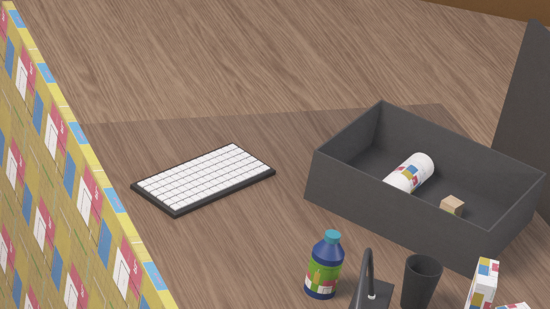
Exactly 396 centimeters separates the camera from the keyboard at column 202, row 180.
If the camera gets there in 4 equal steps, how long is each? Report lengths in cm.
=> That would be 99 centimeters.
